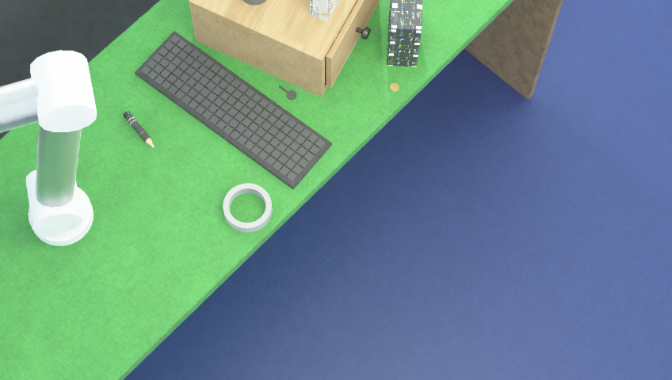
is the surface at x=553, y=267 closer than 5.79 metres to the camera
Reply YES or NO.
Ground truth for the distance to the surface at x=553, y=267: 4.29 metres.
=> YES
